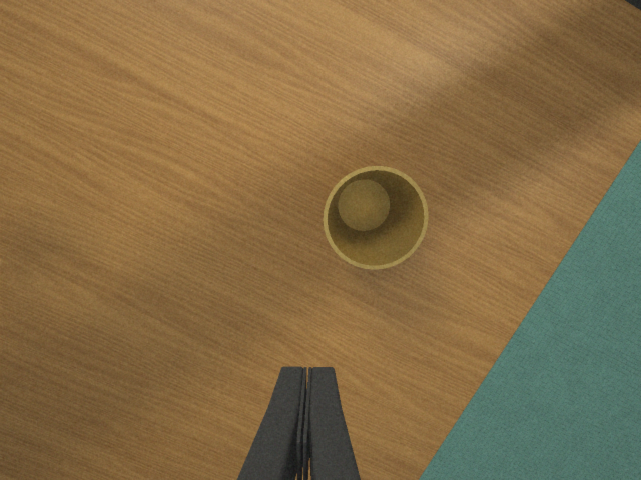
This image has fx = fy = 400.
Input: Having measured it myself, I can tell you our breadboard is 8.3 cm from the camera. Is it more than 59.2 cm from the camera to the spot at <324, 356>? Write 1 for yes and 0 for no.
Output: 0
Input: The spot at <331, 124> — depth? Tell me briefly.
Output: The depth of the spot at <331, 124> is 35.2 cm.
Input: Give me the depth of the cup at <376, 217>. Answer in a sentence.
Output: The range from the camera to the cup at <376, 217> is 36.5 cm.
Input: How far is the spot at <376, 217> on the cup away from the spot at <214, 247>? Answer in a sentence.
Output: Measured point to point, the spot at <376, 217> on the cup and the spot at <214, 247> are 15.2 cm apart.
